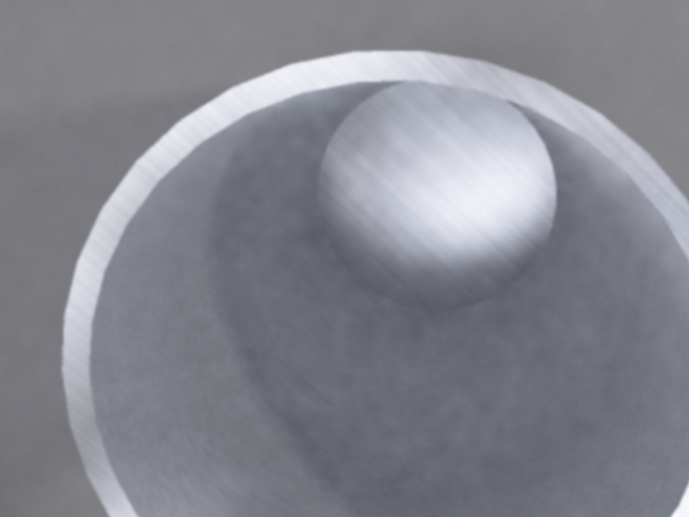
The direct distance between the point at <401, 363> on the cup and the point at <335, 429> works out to 1.1 inches.
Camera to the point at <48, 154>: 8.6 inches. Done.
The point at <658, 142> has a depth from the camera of 7.9 inches.
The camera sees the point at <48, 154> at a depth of 8.6 inches.
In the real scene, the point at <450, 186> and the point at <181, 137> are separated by 4 inches, point to point.
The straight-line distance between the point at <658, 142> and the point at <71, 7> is 4.6 inches.
